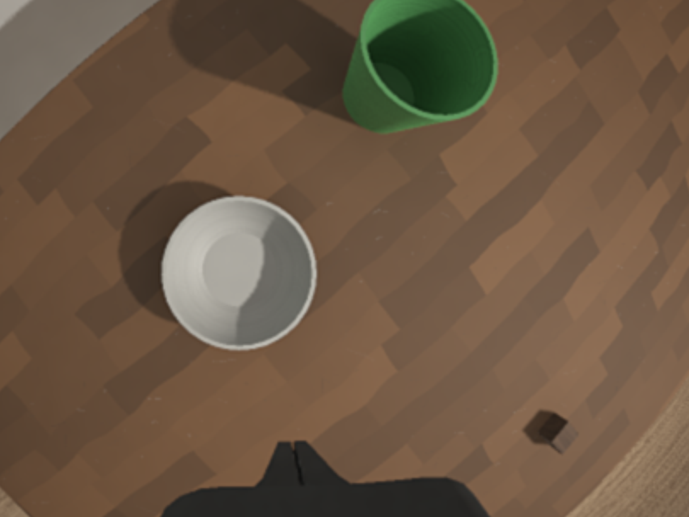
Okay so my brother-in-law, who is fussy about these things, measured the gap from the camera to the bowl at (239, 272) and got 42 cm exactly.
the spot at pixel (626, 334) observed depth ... 53.9 cm
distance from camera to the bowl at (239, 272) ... 42 cm
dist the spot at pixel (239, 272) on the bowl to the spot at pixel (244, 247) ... 2.4 cm
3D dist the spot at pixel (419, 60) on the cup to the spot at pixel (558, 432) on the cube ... 44 cm
